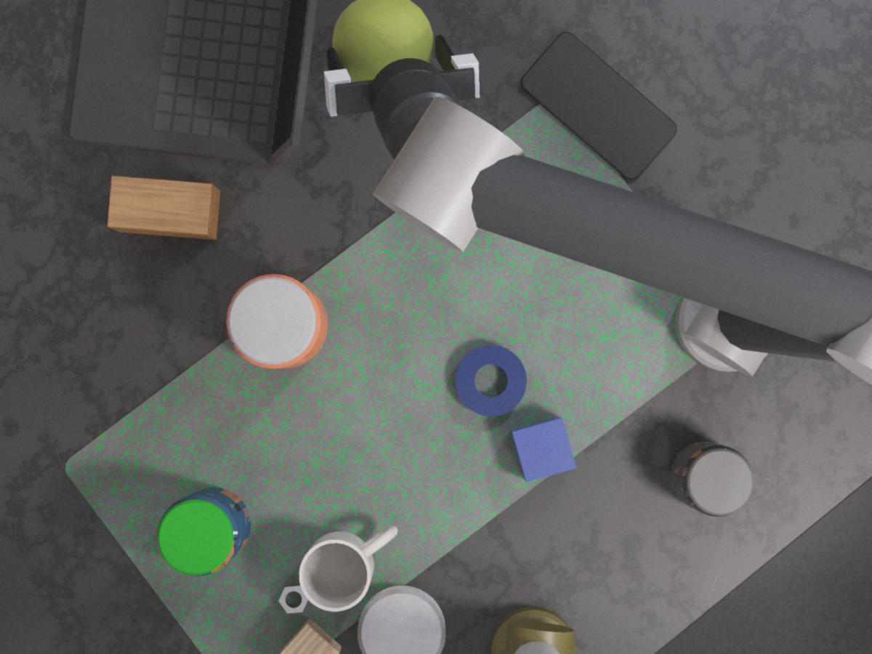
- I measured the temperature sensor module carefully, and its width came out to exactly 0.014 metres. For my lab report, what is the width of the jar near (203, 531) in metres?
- It's about 0.07 metres across.
